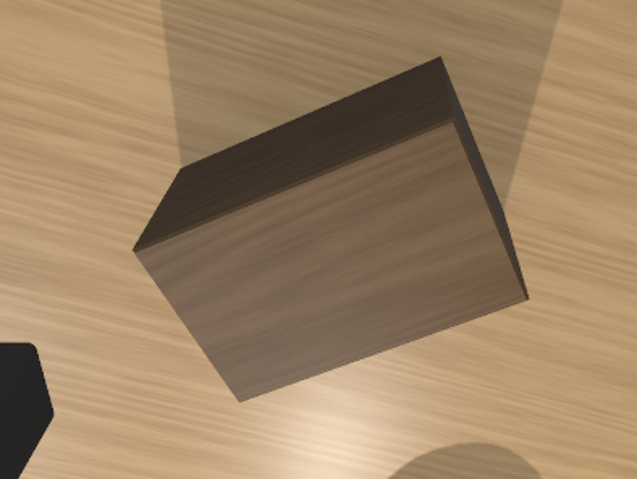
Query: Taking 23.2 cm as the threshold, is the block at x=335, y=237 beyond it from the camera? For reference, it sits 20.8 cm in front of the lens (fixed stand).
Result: No
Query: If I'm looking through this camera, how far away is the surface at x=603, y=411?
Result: Around 30.4 cm
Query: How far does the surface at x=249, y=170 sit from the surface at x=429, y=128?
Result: Around 6.1 cm
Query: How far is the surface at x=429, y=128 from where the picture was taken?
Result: Around 19.1 cm
